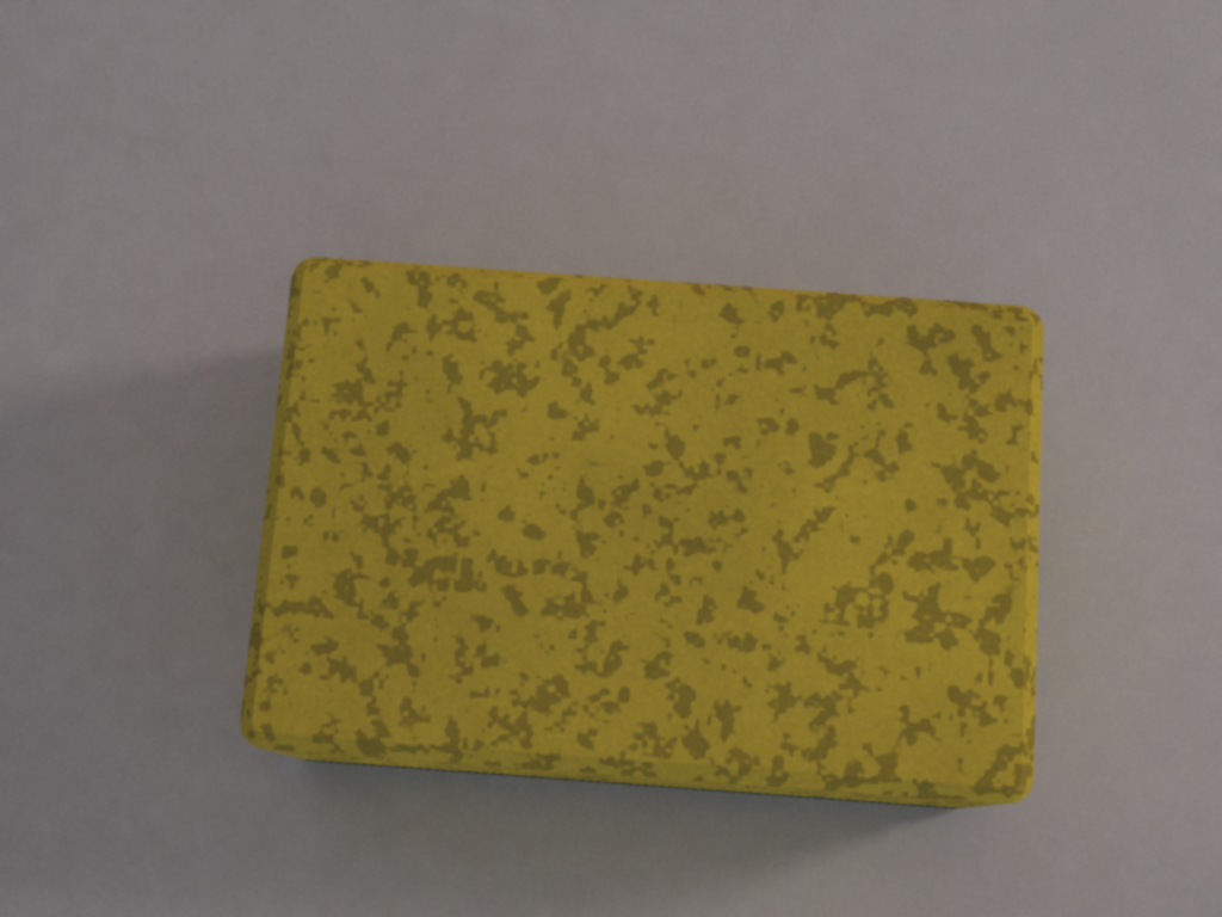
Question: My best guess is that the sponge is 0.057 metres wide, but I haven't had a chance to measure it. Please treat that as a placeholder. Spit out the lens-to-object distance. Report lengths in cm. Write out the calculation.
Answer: Actual size ~ 6.8 cm
Edge pixels: (634, 785), (669, 281)
Size in pixels = sqrt((669 - 634)**2 + (785 - 281)**2) = 505 px
Focal length ~ 1770 px
Distance from the camera = focal length * actual size / size in pixels = 1770 * 6.8 / 505 = 23.8 cm
